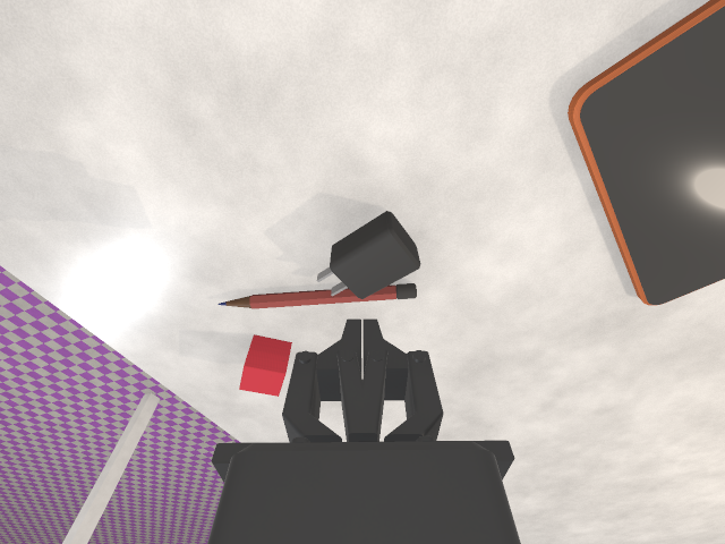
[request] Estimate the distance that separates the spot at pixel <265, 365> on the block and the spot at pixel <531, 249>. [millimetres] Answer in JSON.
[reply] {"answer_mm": 178}
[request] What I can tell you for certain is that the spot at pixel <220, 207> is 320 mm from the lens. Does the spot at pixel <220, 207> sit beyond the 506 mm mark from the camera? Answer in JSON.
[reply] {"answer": false}
